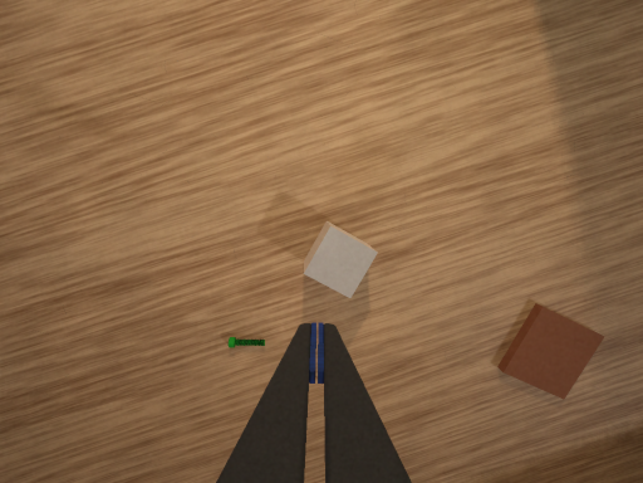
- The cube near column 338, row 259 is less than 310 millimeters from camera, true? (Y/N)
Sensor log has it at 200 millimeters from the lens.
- Y.
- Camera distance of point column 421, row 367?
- 258 millimeters.
